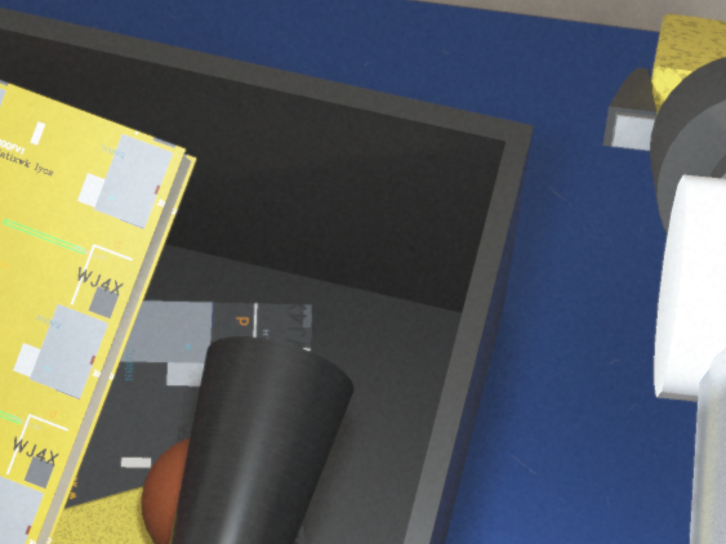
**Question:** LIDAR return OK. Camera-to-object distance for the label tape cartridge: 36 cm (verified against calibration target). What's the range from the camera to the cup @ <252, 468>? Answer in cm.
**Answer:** approx. 109.8 centimetres

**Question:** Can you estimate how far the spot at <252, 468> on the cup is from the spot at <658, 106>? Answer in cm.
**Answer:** approx. 24.3 centimetres

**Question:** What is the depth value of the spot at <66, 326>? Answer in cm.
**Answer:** approx. 106.9 centimetres

